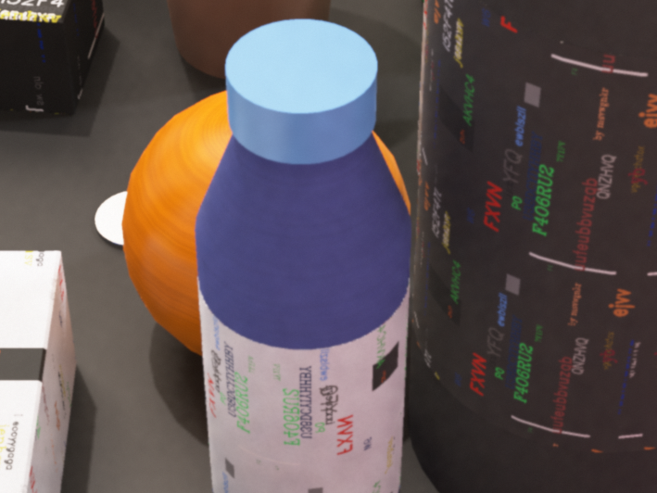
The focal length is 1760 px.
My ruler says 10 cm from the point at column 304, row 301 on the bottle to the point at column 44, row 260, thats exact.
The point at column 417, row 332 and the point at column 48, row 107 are 16.1 cm apart.
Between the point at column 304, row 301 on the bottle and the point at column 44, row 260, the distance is 10 cm.
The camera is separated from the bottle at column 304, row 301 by 32.3 cm.
